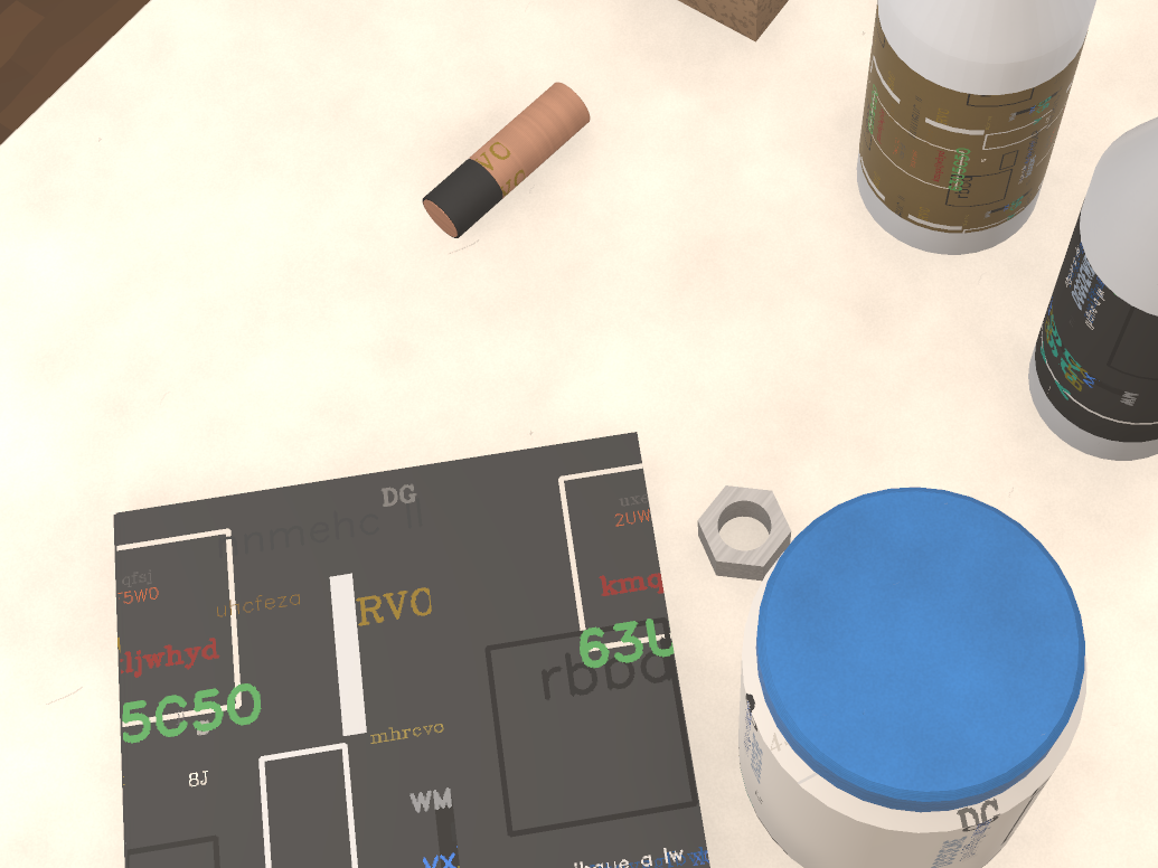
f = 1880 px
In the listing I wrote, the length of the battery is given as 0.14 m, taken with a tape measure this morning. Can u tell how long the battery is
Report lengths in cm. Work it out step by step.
Actual span ~ 14.0 cm (given)
Answer: 14.0 cm
